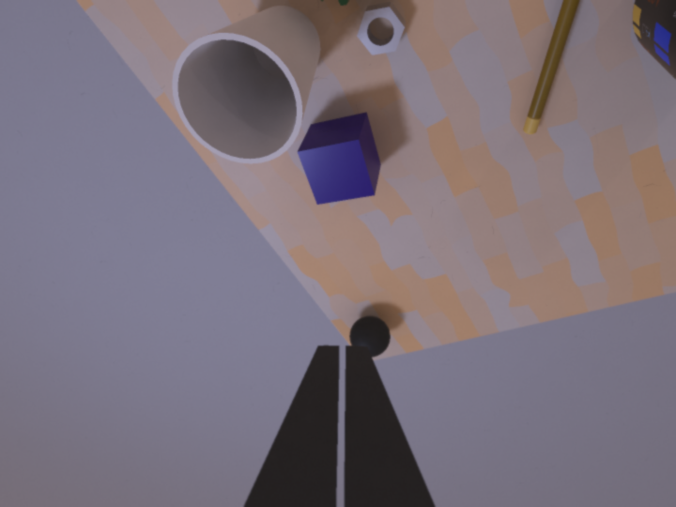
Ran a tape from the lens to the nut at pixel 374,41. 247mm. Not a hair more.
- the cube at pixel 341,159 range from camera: 262mm
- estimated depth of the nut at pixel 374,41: 247mm
